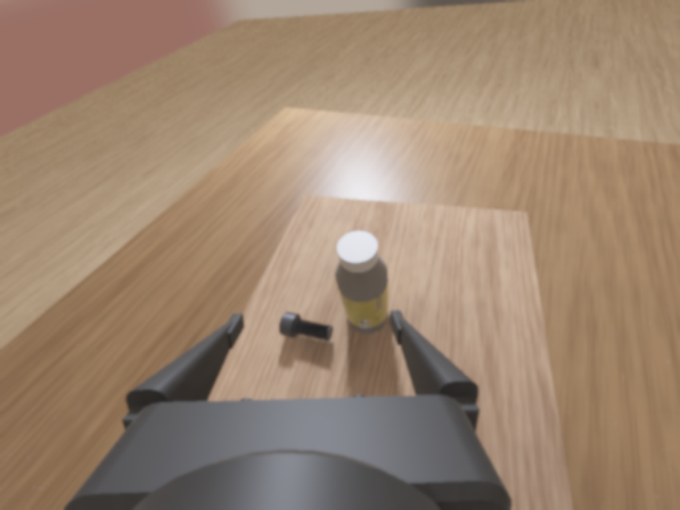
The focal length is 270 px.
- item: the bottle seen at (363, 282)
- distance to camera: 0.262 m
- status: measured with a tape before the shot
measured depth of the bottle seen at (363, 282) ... 0.262 m.
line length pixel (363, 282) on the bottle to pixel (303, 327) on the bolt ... 0.121 m.
